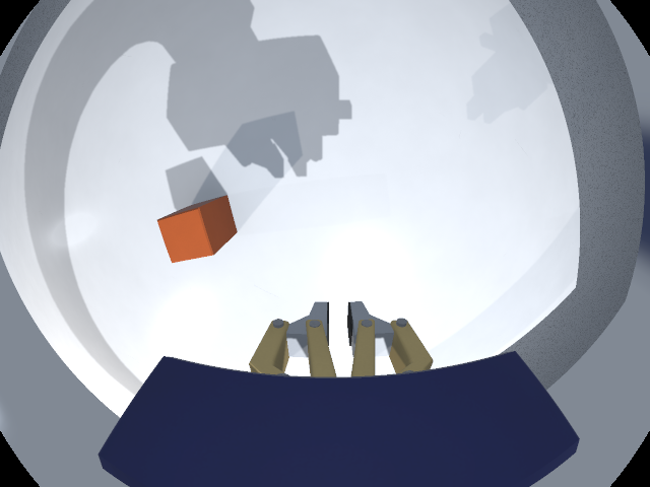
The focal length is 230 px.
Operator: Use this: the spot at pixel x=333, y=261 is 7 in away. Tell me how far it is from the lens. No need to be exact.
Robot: 7 in, as you mentioned.
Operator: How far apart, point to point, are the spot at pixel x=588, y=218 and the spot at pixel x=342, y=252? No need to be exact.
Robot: Straight line: 76 in.
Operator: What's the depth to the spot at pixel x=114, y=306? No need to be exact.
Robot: The camera is 8 in from the spot at pixel x=114, y=306.
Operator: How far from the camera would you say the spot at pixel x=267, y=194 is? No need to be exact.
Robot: The depth is 6 in.
